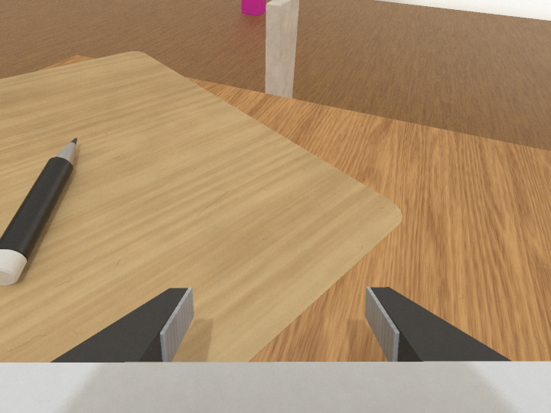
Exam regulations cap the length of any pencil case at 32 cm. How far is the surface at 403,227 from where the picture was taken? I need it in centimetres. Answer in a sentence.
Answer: The depth is 21.9 centimetres.
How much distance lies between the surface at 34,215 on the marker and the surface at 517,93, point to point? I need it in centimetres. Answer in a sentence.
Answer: I'd say 252.5 centimetres.
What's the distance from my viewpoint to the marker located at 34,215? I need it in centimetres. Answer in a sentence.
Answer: Its depth is about 19.5 centimetres.
